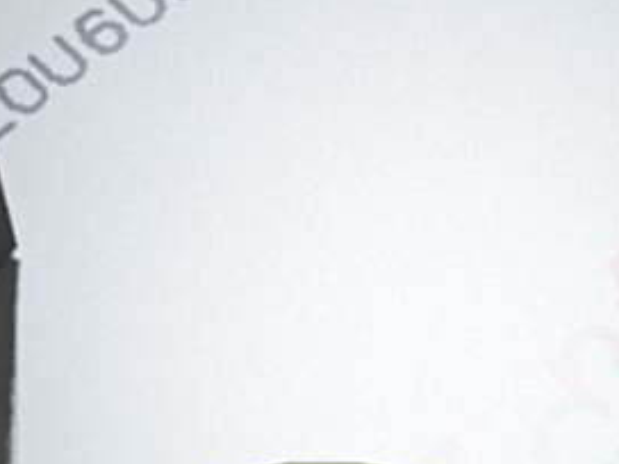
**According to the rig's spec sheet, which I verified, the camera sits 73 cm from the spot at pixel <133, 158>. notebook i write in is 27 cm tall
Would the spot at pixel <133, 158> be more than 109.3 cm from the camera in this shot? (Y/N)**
N

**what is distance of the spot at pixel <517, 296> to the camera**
71 cm

